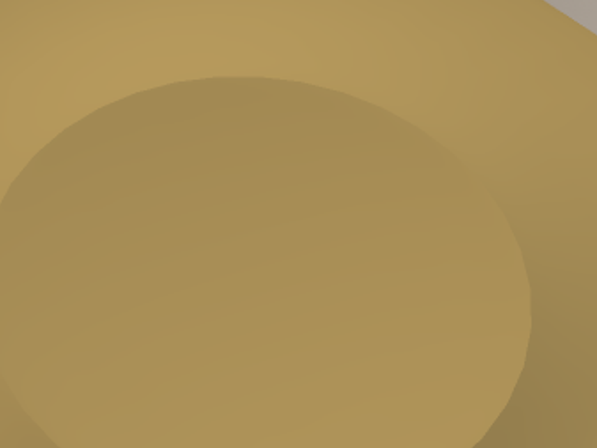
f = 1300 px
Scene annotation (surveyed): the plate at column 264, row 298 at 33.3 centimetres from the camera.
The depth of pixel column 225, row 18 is 38.8 centimetres.
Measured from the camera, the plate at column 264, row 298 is 33.3 centimetres away.
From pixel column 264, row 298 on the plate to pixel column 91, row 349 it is 4.7 centimetres.
